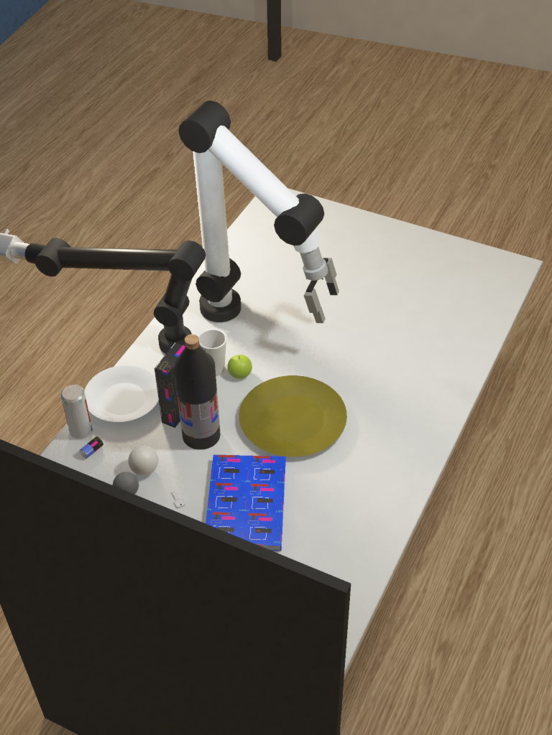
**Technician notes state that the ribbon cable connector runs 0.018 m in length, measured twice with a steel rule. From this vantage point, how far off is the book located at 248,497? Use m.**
2.23 m.

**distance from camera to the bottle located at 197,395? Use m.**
2.21 m.

